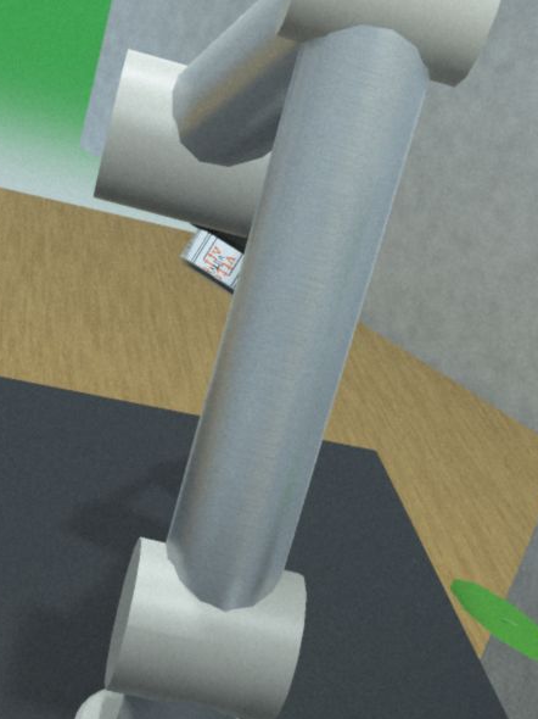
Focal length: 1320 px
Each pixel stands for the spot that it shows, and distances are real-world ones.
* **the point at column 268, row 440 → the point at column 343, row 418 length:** 2913 mm.
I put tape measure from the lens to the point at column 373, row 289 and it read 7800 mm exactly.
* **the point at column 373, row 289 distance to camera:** 7800 mm.
